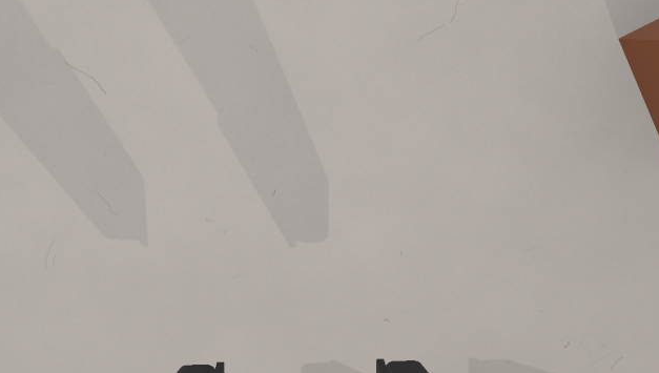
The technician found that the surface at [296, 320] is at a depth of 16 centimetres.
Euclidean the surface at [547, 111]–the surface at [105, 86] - 10.1 centimetres
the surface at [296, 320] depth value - 16 centimetres
